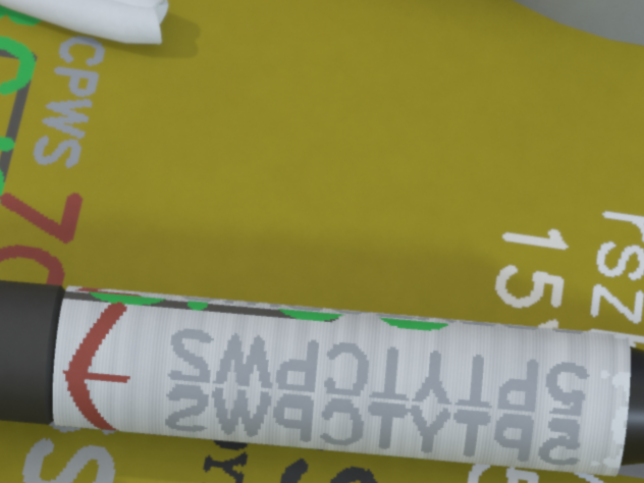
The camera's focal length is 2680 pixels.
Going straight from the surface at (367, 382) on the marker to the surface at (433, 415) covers 0.9 cm.
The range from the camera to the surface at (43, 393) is 33.1 cm.
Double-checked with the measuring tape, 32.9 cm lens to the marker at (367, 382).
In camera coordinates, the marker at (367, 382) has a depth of 32.9 cm.
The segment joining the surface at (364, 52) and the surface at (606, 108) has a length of 3.4 cm.
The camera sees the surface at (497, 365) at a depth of 33 cm.
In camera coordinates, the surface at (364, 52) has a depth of 37.5 cm.
